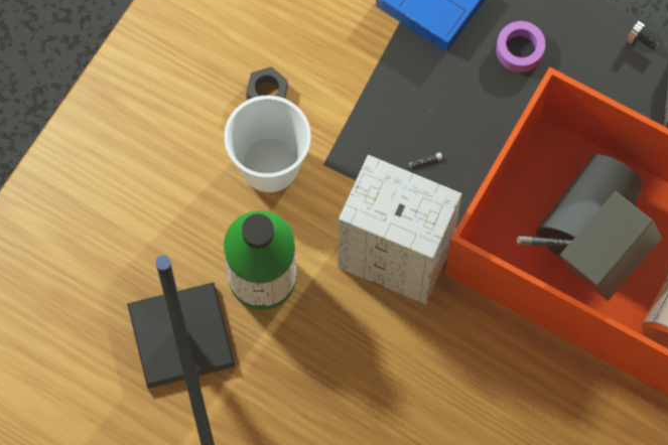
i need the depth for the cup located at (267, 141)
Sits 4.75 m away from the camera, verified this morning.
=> The cup located at (267, 141) sits 4.75 m from the camera.
